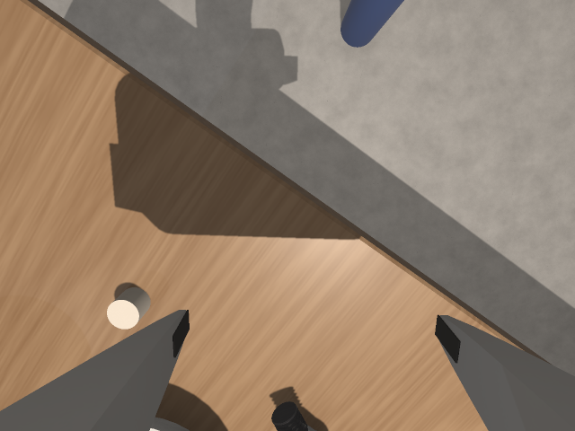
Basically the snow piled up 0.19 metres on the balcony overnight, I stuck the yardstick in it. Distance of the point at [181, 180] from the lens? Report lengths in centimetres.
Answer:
19.6 centimetres.
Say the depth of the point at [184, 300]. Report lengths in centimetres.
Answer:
21.3 centimetres.
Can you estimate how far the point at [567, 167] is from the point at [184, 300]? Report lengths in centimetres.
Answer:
116 centimetres.
